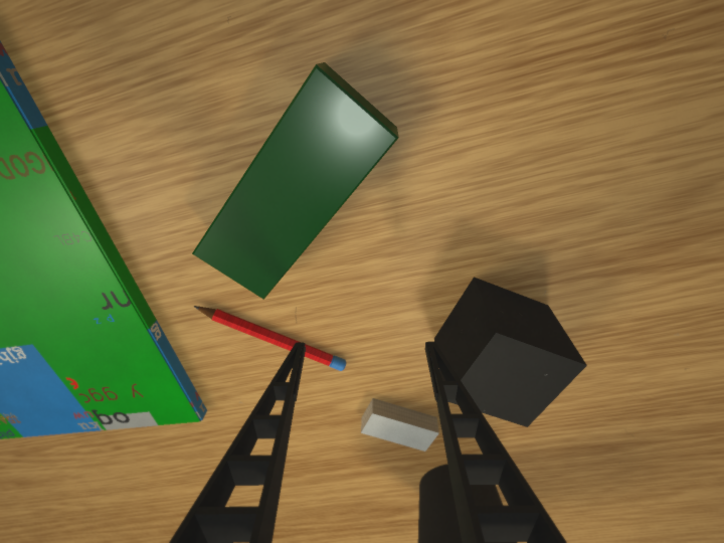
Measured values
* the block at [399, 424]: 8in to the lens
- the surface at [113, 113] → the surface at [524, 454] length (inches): 10
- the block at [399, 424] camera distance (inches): 8
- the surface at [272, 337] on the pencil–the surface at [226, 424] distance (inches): 3
